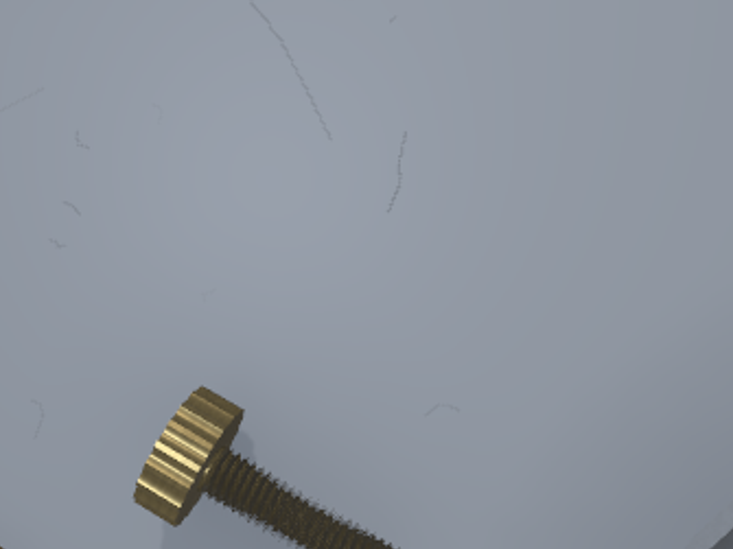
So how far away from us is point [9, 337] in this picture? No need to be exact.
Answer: I'd estimate 8 in.
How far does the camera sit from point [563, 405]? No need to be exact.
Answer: Around 7 in.
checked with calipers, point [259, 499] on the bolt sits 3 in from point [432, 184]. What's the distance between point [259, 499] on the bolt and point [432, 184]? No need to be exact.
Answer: 3 in
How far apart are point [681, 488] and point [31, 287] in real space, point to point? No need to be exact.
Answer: It comes to 6 in.
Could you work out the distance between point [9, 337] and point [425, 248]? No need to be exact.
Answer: Straight line: 4 in.
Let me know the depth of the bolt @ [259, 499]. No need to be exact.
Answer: The depth is 7 in.
